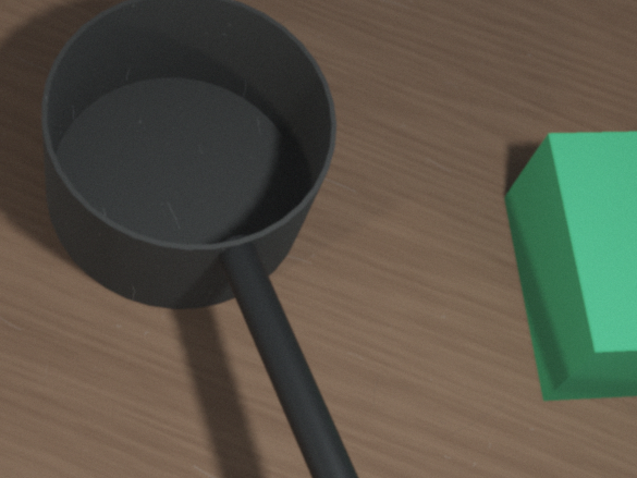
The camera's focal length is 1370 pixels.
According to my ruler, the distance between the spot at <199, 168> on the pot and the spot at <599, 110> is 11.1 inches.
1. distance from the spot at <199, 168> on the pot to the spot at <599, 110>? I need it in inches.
11.1 inches
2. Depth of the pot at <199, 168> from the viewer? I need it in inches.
34.4 inches
